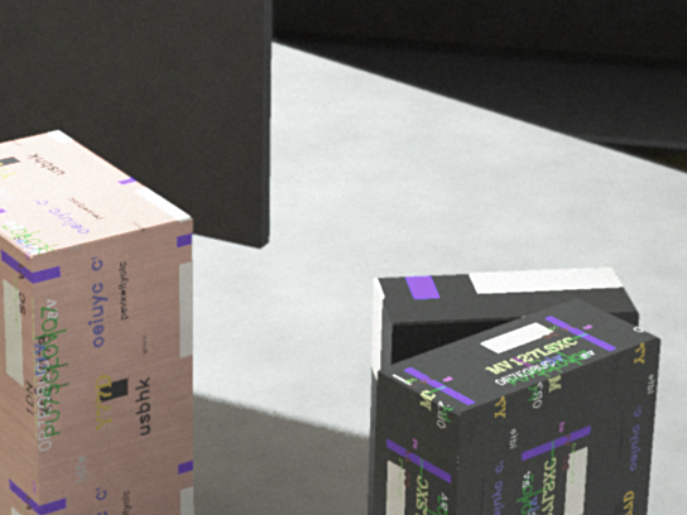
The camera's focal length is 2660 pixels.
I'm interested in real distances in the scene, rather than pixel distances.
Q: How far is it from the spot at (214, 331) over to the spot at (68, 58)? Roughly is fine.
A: The distance is about 16 centimeters.
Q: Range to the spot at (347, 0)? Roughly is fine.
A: Around 299 centimeters.
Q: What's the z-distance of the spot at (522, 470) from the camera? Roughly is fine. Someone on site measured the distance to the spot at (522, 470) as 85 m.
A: Roughly 85 centimeters. The 85 m figure must have the wrong number or unit.
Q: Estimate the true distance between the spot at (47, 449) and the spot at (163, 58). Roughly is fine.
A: I'd say 27 centimeters.
